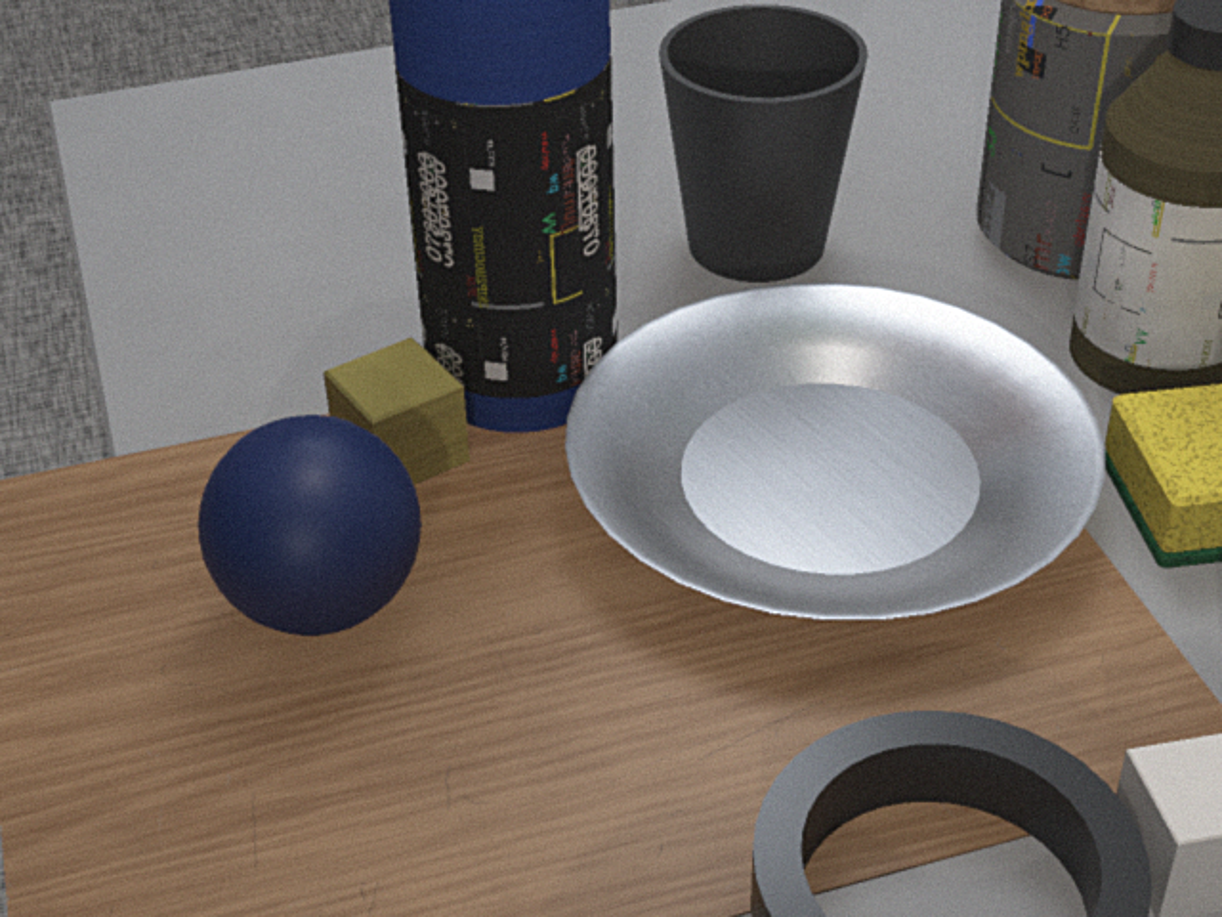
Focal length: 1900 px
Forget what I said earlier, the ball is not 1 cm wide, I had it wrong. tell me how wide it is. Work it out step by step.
Depth ≈ 56.1 cm
Edges: (199, 525), (421, 525)
Size in the image = 421 - 199 = 222 px
True size = depth · size in the image / focal length = 56.1 · 222 / 1900 = 6.6 cm
